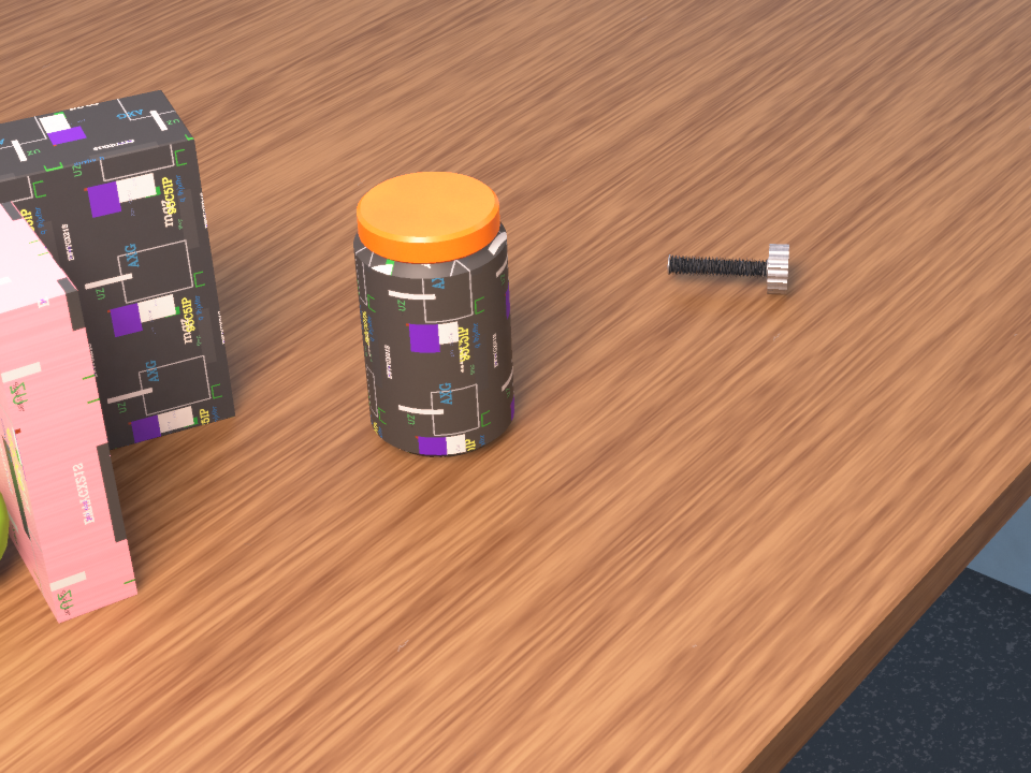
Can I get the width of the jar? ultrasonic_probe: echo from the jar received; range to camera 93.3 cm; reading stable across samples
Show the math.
Distance from the camera ≈ 93.3 cm (as stated)
Opposite edges: (360, 319), (509, 309)
Apparent size = √((509 − 360)² + (319 − 309)²) = 149 px
Focal length ≈ 1880 px
True size = distance from the camera × apparent size / focal length = 93.3 × 149 / 1880 = 7.4 cm
